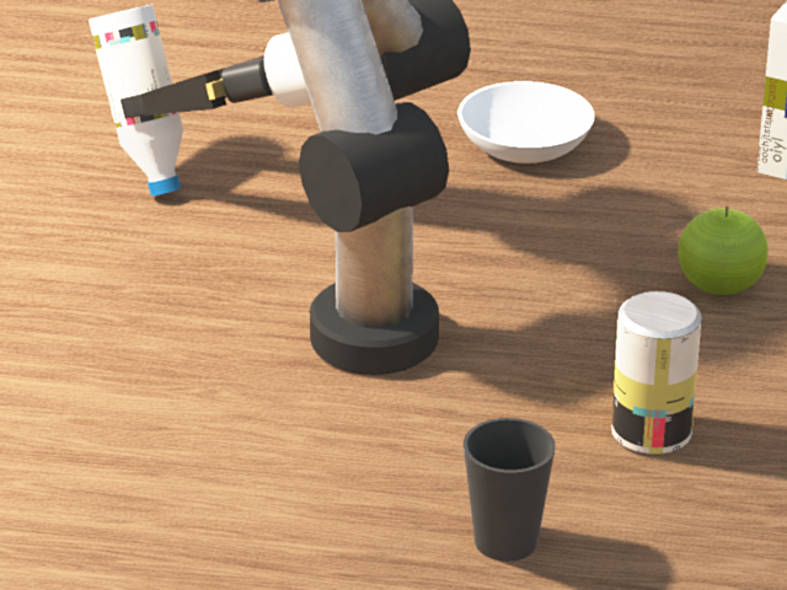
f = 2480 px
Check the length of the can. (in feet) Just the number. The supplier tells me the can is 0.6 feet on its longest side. 0.6
